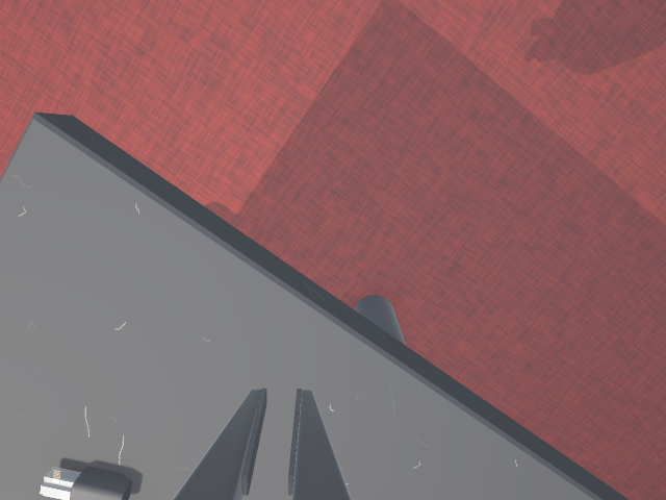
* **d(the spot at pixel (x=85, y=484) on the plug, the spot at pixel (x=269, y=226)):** 708 mm
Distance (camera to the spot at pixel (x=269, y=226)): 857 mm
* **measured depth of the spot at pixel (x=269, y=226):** 857 mm
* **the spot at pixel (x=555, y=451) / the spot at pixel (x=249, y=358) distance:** 174 mm
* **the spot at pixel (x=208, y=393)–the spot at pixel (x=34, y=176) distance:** 118 mm
